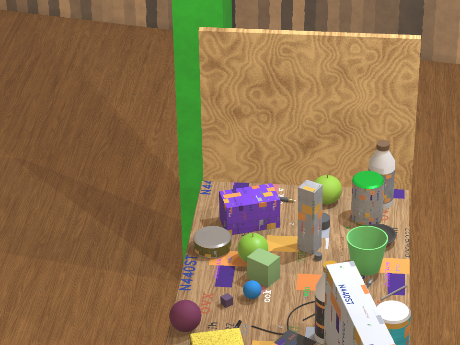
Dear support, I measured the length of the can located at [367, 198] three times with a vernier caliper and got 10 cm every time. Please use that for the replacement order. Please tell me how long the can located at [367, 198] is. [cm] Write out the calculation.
Actual size = 10.0 cm (given)
So the length is 10.0 cm.
